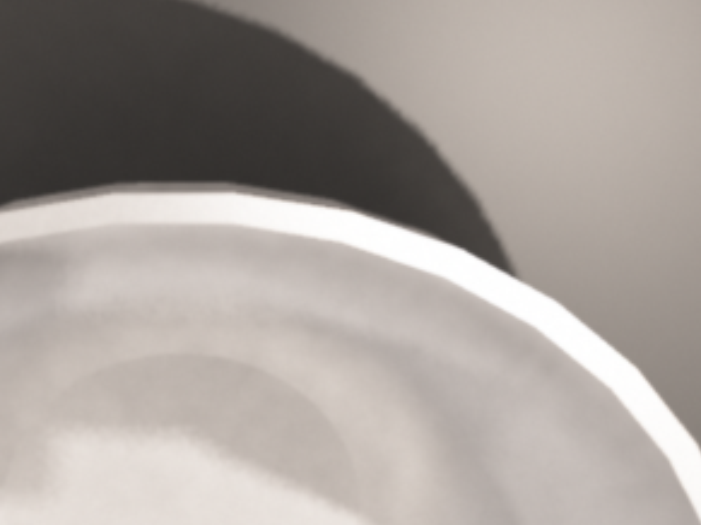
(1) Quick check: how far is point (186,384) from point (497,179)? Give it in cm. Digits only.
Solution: 5.3
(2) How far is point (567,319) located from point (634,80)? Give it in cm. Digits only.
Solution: 5.4
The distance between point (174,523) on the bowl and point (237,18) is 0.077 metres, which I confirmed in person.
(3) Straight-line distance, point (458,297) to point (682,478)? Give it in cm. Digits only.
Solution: 3.1
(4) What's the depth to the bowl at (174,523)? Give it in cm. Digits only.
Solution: 18.6
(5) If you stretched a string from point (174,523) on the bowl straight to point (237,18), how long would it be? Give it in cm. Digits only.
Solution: 7.7
